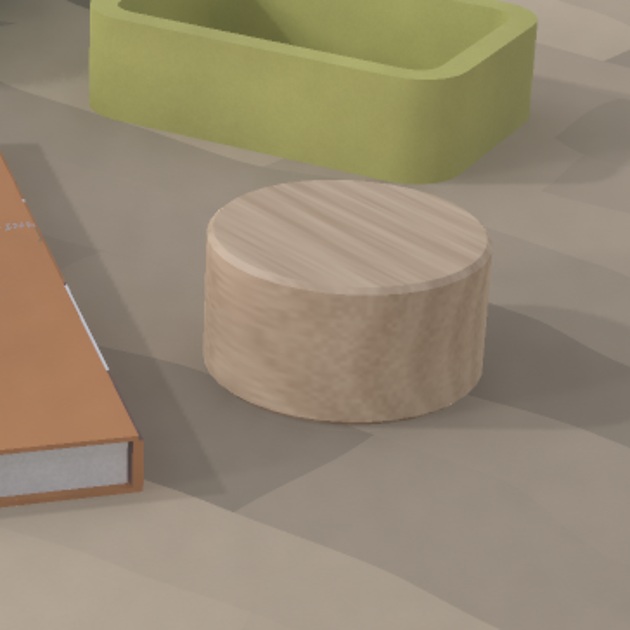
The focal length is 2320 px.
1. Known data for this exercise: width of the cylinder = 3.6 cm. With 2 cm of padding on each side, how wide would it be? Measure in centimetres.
7.6 cm
